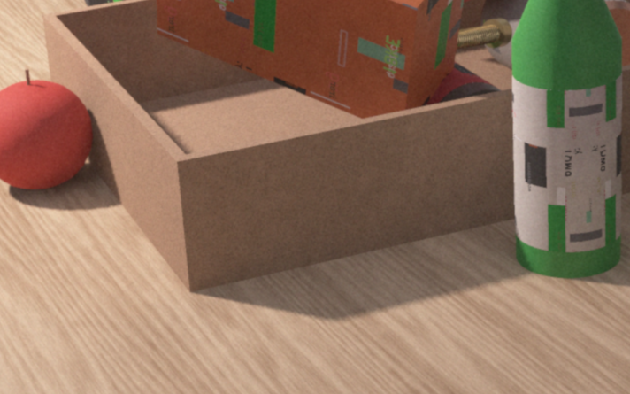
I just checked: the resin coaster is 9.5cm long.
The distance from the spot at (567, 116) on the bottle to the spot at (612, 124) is 2.7cm.
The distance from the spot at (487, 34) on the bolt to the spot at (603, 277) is 24.9cm.
